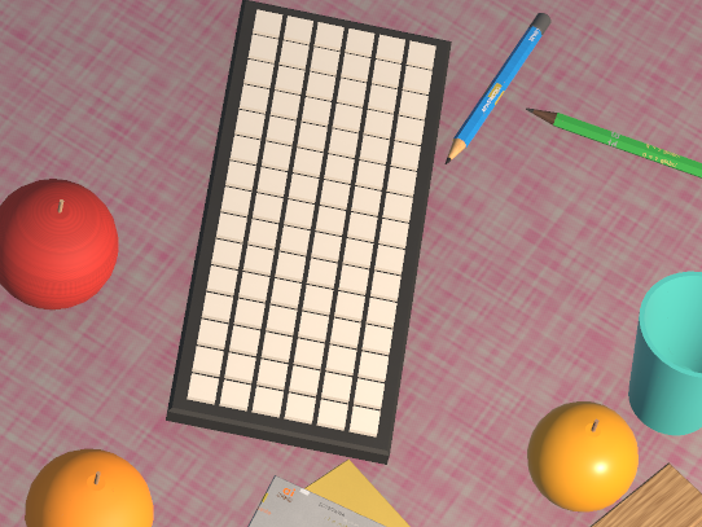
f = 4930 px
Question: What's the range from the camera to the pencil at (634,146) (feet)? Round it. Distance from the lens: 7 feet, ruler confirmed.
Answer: 7 feet.

